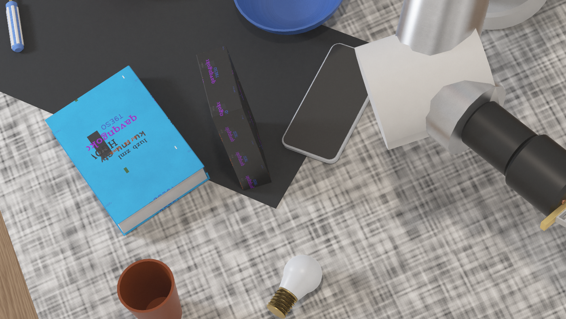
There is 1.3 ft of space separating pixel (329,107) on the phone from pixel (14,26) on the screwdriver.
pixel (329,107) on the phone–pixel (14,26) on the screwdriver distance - 1.3 ft
